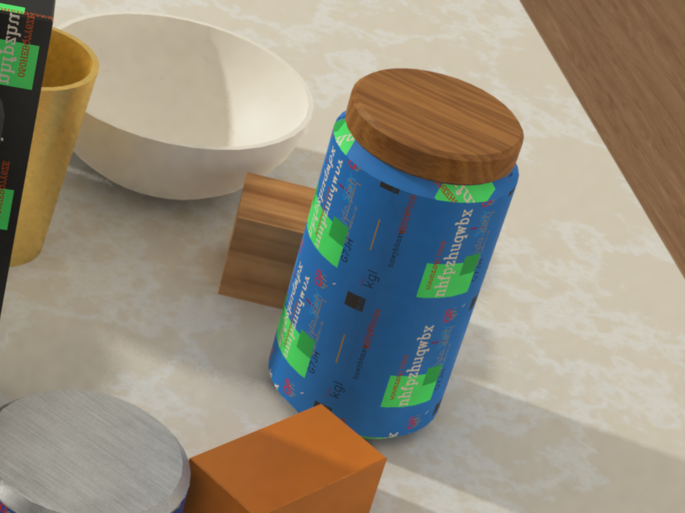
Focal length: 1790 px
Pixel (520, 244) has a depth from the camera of 992 millimetres.
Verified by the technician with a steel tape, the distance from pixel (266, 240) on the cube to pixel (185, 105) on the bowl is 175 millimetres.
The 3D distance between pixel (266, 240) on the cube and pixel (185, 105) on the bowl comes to 175 millimetres.
